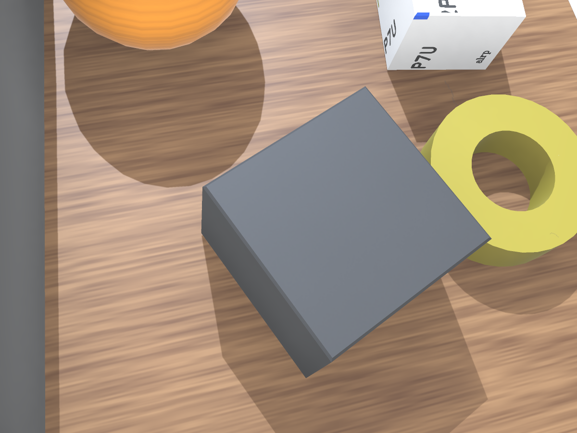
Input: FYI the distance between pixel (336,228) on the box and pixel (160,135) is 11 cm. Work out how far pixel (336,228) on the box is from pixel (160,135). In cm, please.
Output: The answer is 11 cm.
